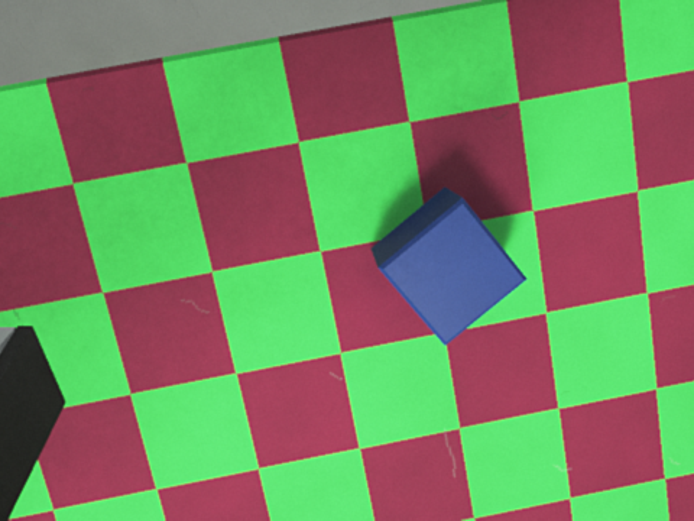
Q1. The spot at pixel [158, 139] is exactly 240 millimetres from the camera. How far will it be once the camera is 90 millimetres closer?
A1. 150 millimetres

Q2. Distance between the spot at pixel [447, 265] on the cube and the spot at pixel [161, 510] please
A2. 146 millimetres

